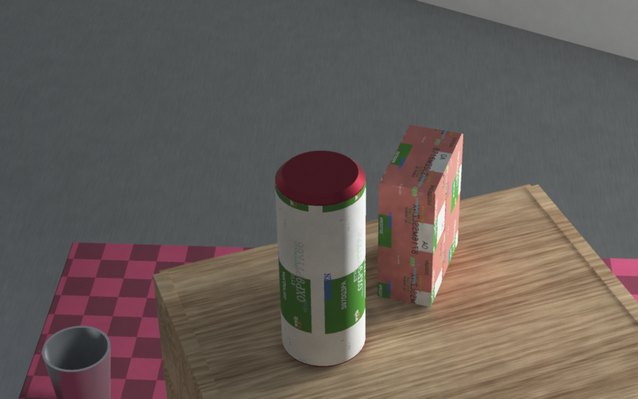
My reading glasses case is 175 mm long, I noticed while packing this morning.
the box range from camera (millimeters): 865
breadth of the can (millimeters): 52
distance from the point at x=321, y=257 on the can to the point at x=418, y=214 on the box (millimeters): 89
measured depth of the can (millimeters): 805
